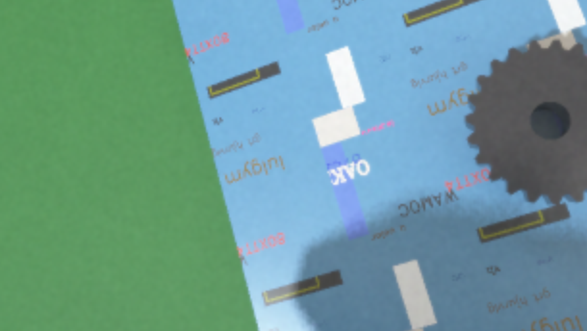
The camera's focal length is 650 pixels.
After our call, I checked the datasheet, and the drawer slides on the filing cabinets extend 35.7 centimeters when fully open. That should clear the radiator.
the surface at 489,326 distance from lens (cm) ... 14.9
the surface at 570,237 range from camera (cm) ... 14.5
